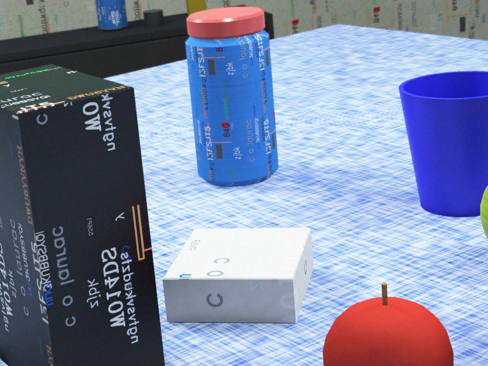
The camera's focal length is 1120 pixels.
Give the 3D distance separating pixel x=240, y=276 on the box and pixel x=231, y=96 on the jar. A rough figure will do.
Approximately 25 centimeters.
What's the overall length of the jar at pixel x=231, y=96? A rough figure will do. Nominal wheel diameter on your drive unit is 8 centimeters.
Approximately 14 centimeters.
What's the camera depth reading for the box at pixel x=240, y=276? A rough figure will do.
About 63 centimeters from the camera.
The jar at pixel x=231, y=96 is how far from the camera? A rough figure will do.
Somewhere near 85 centimeters.
